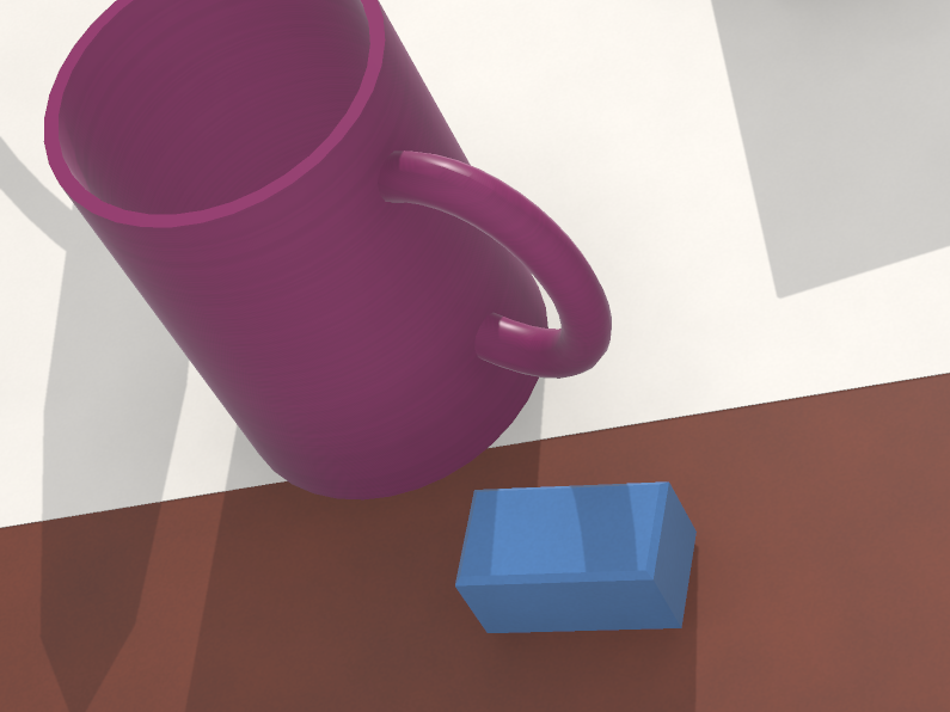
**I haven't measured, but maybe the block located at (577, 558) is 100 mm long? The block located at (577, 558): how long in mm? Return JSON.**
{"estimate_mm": 45}

